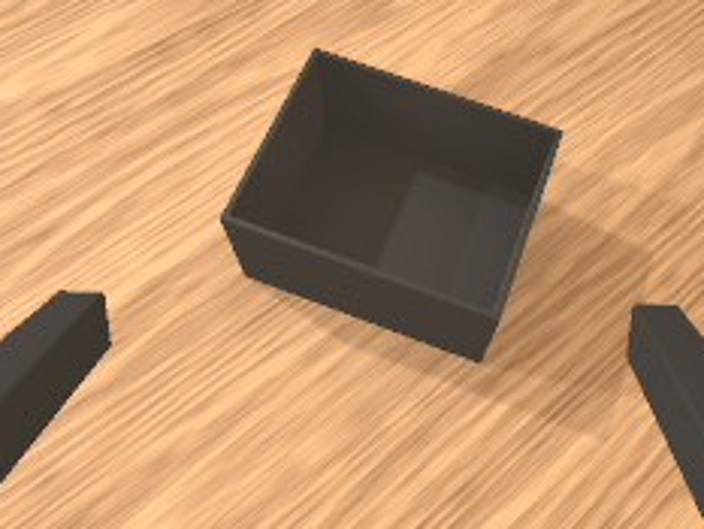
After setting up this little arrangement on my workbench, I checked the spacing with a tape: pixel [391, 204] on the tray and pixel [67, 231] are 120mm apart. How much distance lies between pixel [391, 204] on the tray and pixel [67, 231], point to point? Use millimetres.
Straight line: 120mm.
